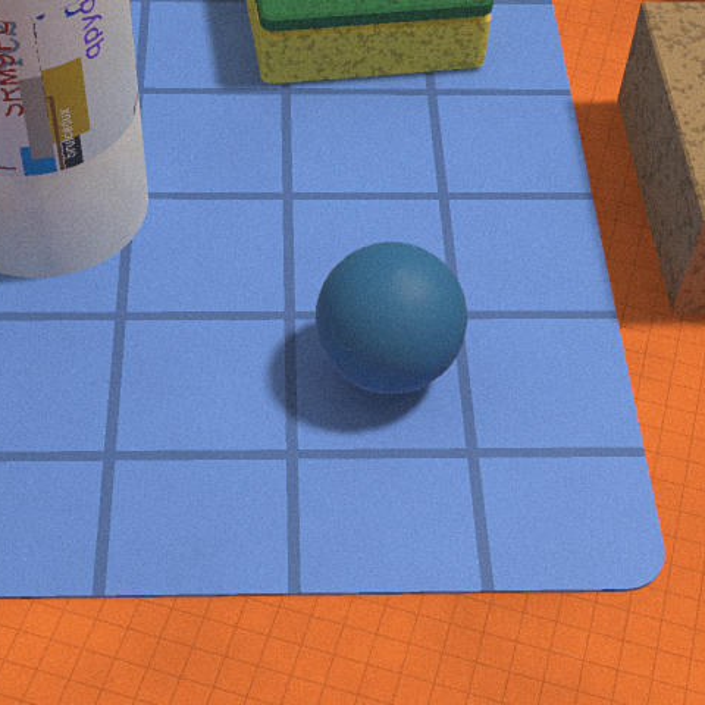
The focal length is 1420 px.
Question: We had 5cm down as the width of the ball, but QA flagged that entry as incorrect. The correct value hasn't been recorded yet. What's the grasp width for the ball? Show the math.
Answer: Depth ≈ 36.2 cm
Edges: (316, 317), (467, 317)
Size in pixels = 467 − 316 = 151 px
True size = depth × size in pixels ÷ focal length = 36.2 × 151 ÷ 1420 = 3.8 cm
